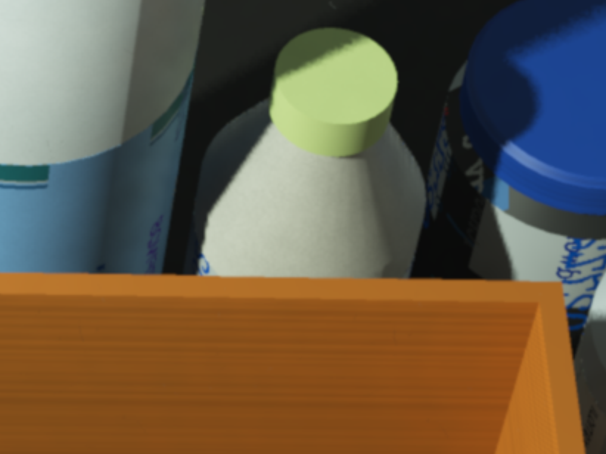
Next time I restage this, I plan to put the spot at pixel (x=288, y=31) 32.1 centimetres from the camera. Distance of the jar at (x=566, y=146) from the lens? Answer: The scene depth at the jar at (x=566, y=146) is 100.7 centimetres.
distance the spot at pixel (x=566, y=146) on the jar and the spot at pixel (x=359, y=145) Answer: The segment joining the spot at pixel (x=566, y=146) on the jar and the spot at pixel (x=359, y=145) has a length of 7.2 centimetres.
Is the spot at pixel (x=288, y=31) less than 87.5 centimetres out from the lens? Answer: No
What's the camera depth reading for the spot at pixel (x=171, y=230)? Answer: The spot at pixel (x=171, y=230) sits 111.3 centimetres from the camera.
